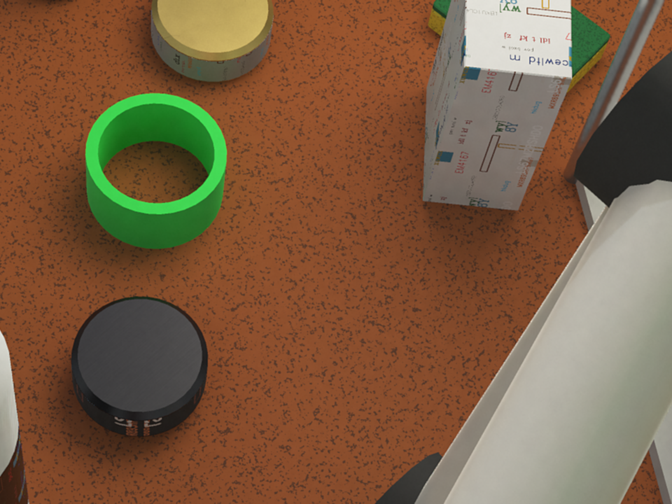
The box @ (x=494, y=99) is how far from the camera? 1.096 metres
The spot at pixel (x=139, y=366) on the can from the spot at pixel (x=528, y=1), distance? 0.331 metres
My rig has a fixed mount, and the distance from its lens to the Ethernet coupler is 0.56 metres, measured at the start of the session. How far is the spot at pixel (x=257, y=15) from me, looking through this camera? 1.228 metres
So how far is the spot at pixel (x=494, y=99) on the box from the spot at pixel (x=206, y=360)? 0.243 metres
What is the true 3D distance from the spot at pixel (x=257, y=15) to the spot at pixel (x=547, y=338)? 0.644 metres
